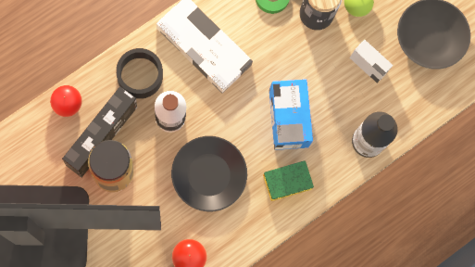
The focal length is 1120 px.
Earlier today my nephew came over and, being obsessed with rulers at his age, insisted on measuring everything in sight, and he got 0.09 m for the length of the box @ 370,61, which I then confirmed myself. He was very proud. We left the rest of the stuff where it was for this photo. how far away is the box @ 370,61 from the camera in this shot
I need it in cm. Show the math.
Actual size ≈ 9.0 cm, as given
Endpoints: (357, 48), (385, 74)
Size in pixels = √((385 − 357)² + (74 − 48)²) = 38 px
Distance = focal length × actual size / size in pixels = 1120 × 9.0 / 38 = 265.3 cm
